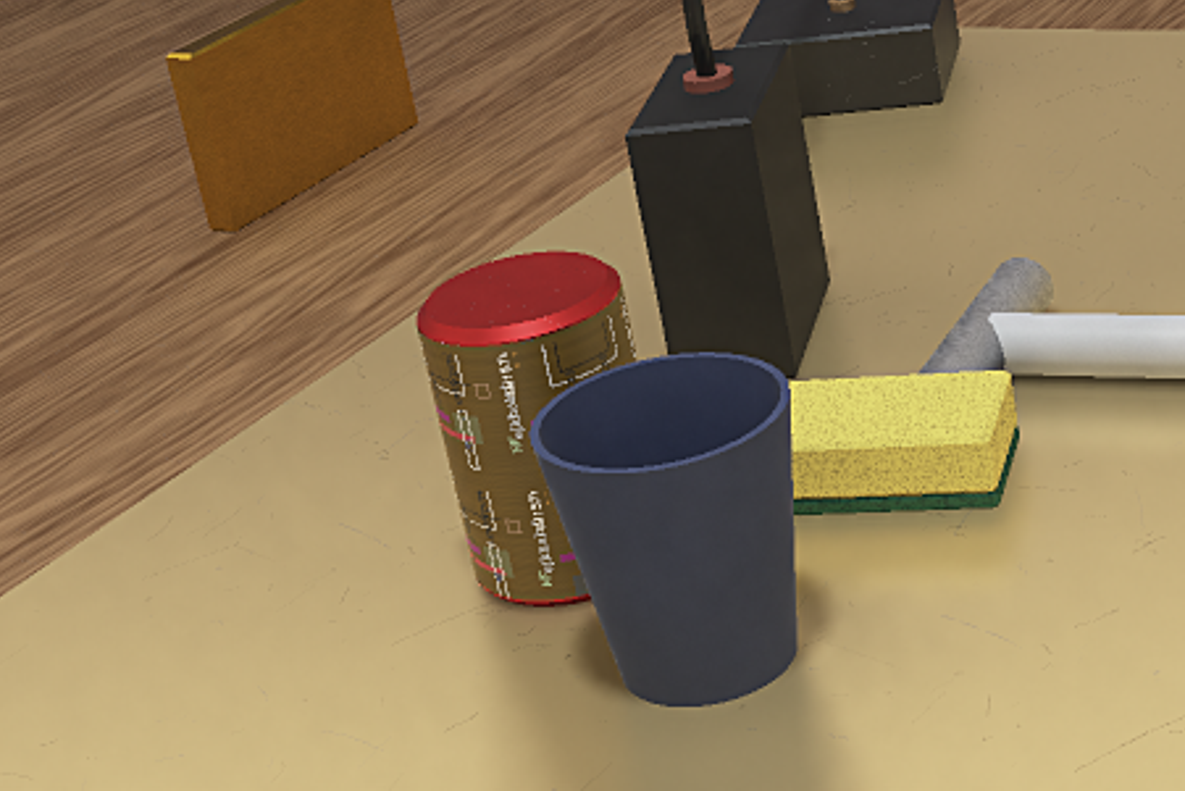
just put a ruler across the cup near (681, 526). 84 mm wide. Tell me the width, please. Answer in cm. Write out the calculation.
Actual span ≈ 8.4 cm (as stated)
No estimate is needed, so the answer is 8.4 cm.
